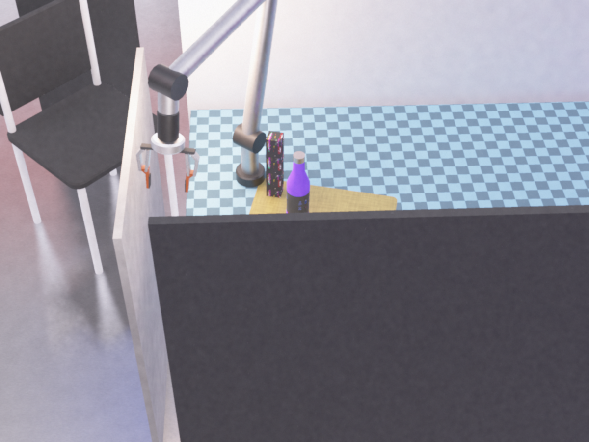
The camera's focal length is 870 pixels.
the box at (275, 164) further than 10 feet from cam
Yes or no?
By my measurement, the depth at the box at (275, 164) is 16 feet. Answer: Yes
